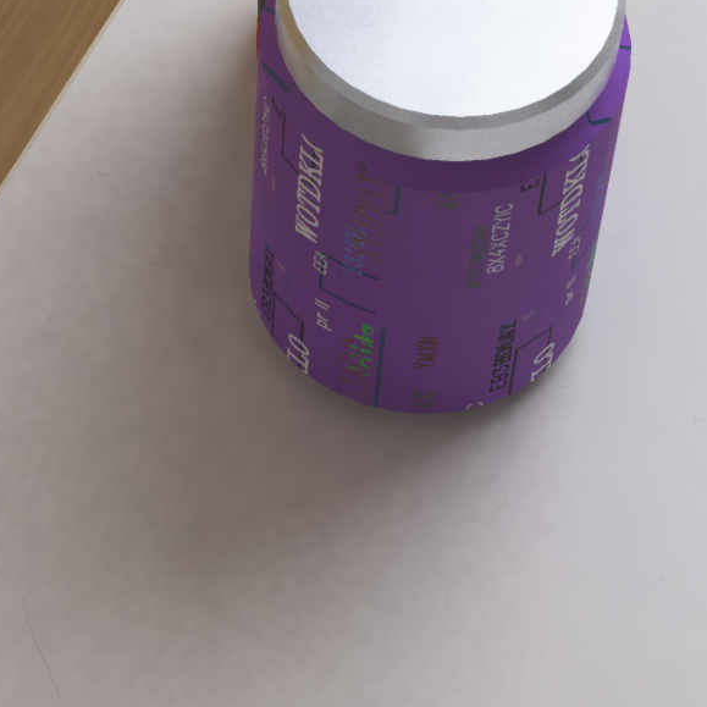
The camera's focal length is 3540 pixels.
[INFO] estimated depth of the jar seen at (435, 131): 72.8cm
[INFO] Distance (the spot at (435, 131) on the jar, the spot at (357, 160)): 2.2cm
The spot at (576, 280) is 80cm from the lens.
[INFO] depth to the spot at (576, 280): 80cm
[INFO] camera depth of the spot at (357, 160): 74cm
